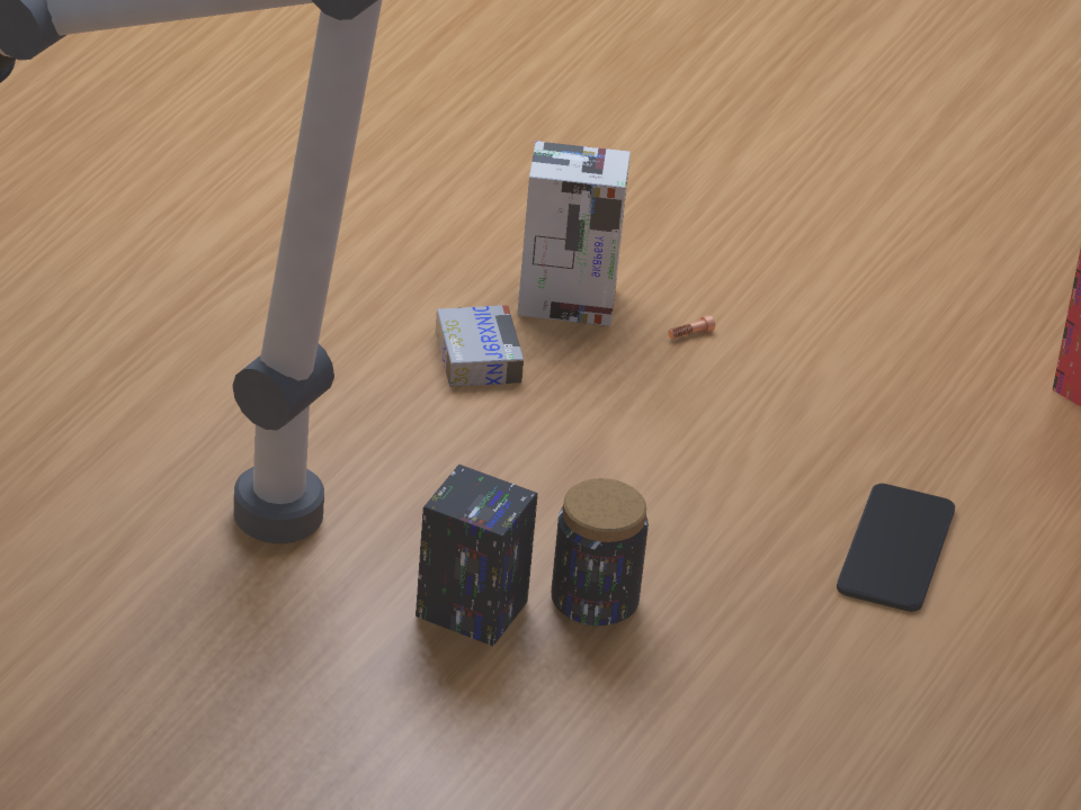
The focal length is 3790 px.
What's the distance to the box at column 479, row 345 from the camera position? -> approximately 3.55 m
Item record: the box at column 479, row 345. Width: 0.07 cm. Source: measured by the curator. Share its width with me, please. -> Roughly 0.07 m. The 0.07 cm figure must have the wrong number or unit.
